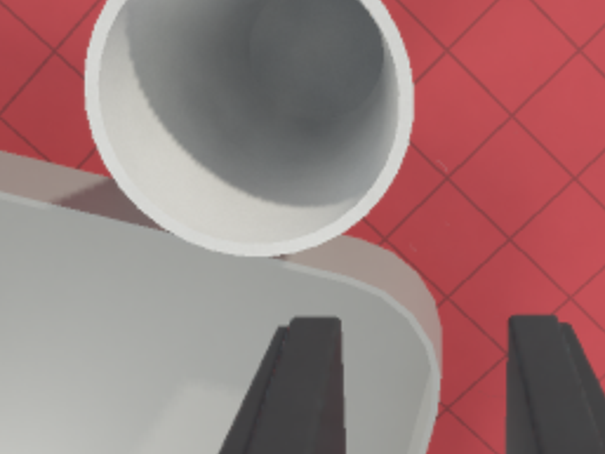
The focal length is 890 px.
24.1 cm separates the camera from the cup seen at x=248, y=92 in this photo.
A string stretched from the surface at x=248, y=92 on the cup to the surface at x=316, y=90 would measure 2 cm.
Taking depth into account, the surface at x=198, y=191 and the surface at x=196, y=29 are 4.2 cm apart.
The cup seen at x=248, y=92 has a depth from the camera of 24.1 cm.
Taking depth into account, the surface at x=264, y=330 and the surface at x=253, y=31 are 8.9 cm apart.
